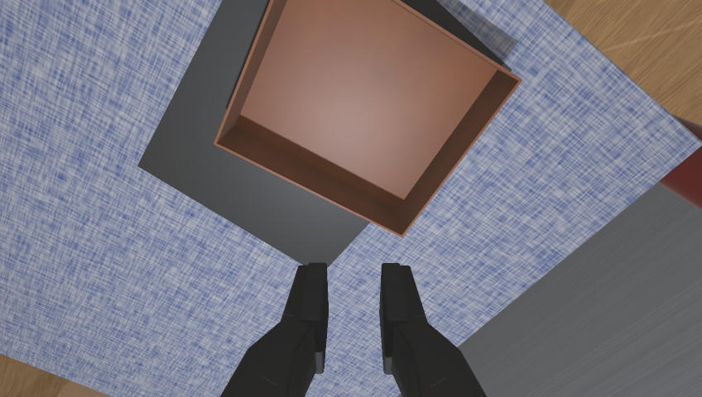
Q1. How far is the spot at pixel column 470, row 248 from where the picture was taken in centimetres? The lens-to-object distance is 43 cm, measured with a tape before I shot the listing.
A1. 43 cm from the camera.

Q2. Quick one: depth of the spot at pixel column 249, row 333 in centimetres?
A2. The depth is 51 cm.

